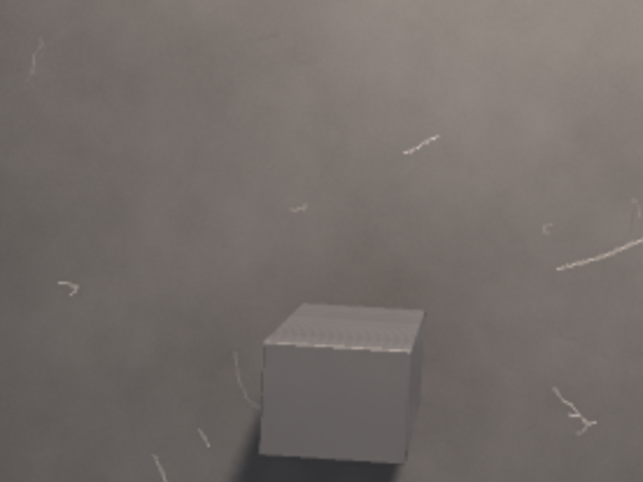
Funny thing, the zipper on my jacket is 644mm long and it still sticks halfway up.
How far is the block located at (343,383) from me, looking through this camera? Roughly 216mm.
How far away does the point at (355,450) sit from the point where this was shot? 218mm.
